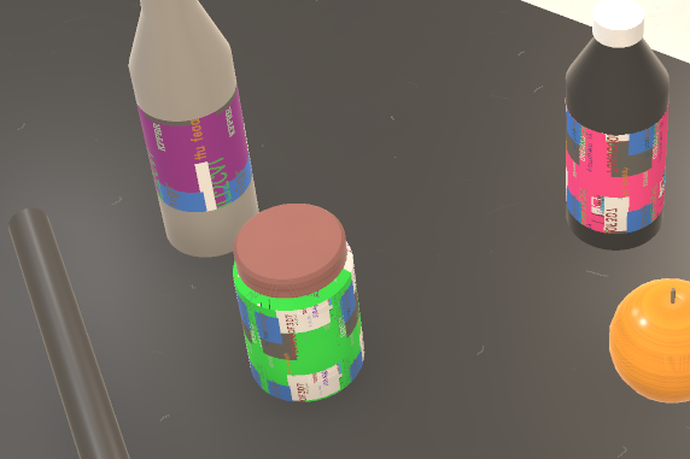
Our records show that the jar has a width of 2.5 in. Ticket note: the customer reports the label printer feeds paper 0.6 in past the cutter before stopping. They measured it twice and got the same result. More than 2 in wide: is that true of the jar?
yes
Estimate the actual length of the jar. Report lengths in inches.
4.5 in
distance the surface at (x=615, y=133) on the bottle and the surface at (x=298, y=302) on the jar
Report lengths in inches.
8.3 in
